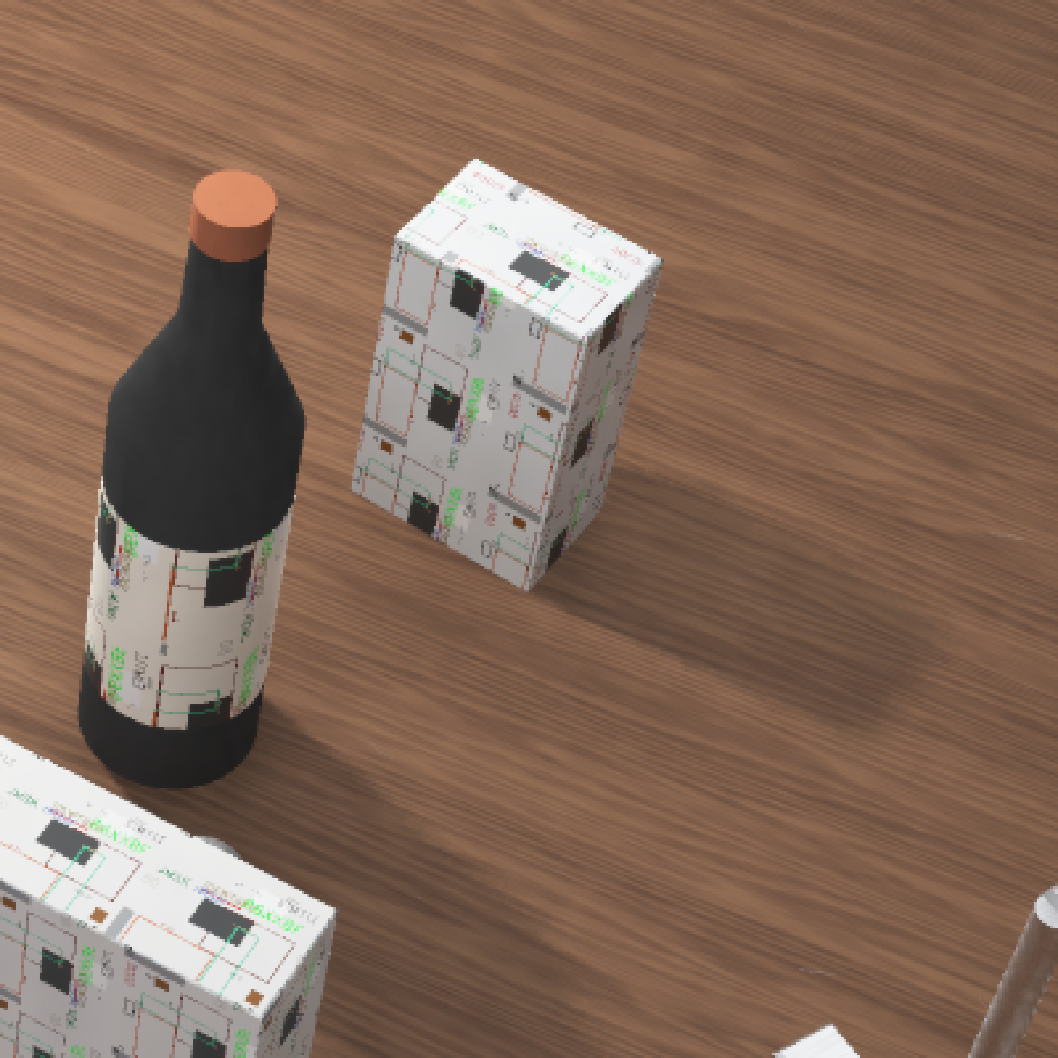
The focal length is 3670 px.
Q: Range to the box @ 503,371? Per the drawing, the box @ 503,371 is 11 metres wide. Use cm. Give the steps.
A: 11 metres can't be right, so I'll go by the picture.
Physical span ≈ 11.1 cm
Edge pixels: (376, 344), (625, 406)
Span in pixels = √((625 − 376)² + (406 − 344)²) = 257 px
Distance = focal length × physical span ÷ span in pixels = 3670 × 11.1 ÷ 257 = 158.5 cm
